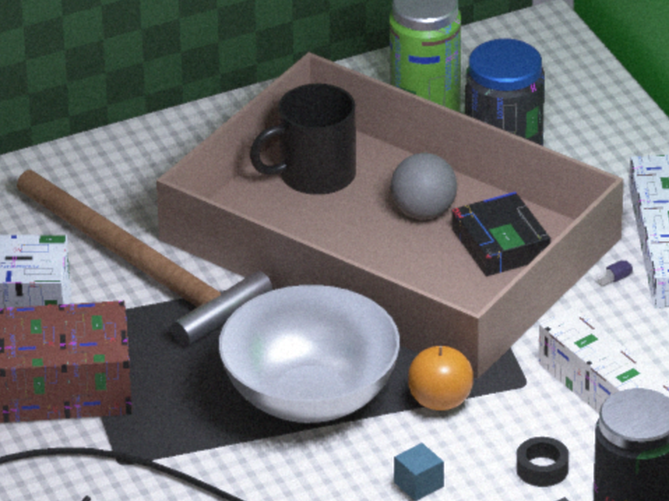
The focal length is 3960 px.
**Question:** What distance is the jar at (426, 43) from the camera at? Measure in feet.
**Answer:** approx. 13.1ft

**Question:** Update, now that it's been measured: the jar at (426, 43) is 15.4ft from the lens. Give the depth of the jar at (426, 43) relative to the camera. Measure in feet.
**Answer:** 15.4ft

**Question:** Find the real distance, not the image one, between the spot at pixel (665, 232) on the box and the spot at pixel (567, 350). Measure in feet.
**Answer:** approx. 0.8ft

